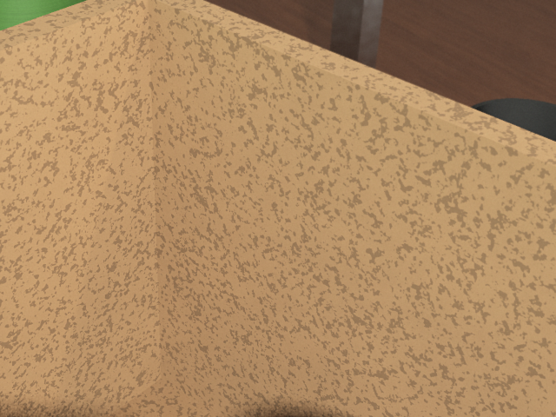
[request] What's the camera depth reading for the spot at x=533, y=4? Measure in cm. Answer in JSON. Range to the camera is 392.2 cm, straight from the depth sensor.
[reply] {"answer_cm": 392.2}
